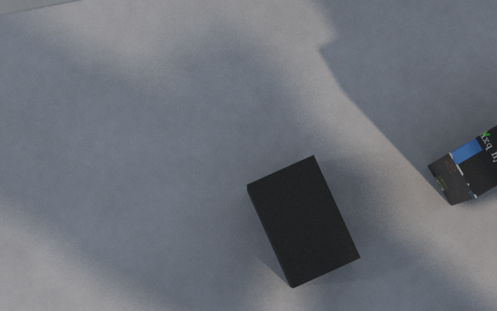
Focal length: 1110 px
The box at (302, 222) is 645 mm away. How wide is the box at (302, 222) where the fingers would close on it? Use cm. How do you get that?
Distance ≈ 64.5 cm, as given
Opposite edges: (268, 237), (336, 206)
Size in pixels = √((336 − 268)² + (237 − 206)²) = 75 px
Actual size = distance × size in pixels ÷ focal length = 64.5 × 75 ÷ 1110 = 4.4 cm
